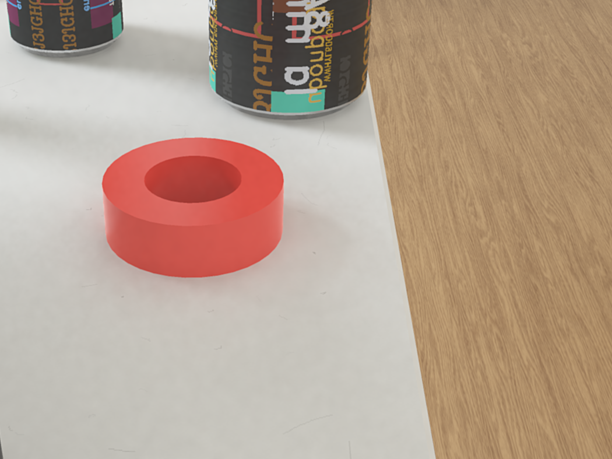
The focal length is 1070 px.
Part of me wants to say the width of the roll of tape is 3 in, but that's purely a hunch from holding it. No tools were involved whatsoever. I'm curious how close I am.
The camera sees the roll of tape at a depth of 12.8 in.
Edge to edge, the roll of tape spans 2.2 in.
